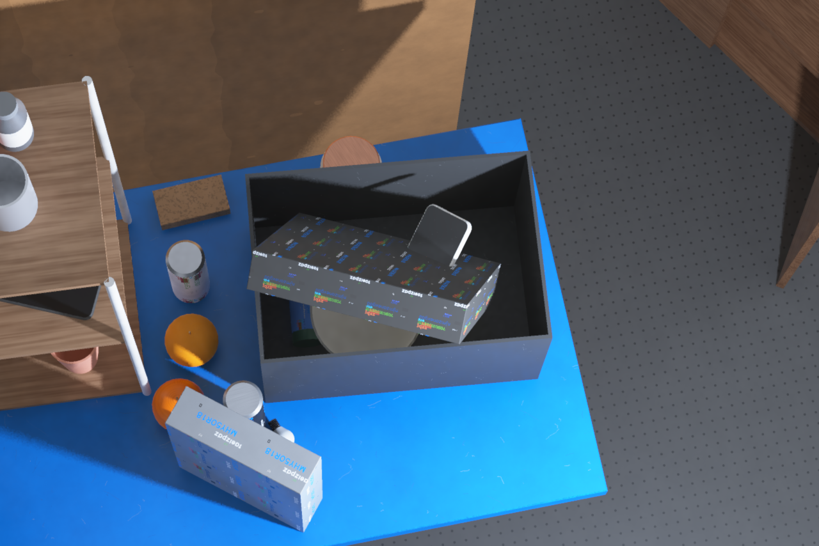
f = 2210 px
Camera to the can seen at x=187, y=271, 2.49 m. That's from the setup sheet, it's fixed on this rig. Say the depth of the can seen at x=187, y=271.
2.49 m
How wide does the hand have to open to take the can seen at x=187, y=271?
0.04 m
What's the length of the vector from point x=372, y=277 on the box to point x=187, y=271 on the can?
0.26 m
